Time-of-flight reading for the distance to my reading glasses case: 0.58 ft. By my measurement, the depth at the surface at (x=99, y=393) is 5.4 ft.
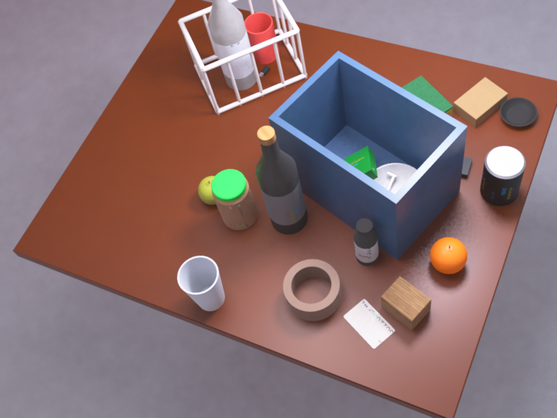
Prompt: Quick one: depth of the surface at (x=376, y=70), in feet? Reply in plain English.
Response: 4.2 ft from the camera.

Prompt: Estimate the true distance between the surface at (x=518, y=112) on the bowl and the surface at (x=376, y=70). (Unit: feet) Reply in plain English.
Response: 0.8 ft

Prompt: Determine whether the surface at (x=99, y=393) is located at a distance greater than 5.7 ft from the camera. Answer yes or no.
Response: no

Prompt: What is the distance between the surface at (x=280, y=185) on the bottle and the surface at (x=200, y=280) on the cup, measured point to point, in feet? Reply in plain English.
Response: Straight line: 0.7 ft.

